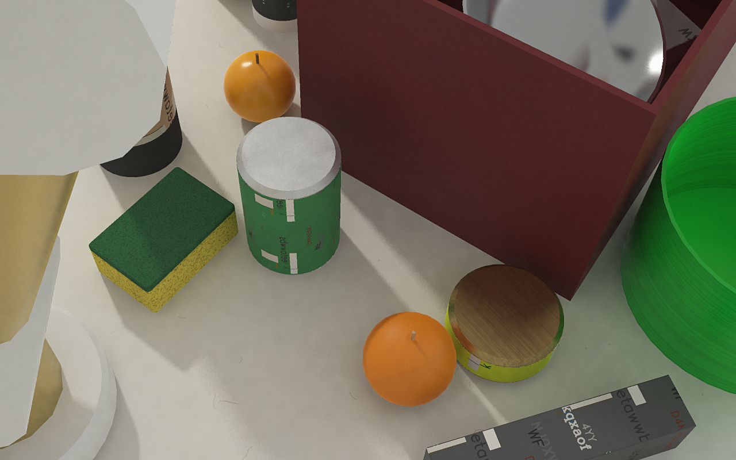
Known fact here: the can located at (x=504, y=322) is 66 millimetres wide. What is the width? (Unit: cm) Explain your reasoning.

Actual span = 6.6 cm (as stated)
No estimate is needed, so the answer is 6.6 cm.
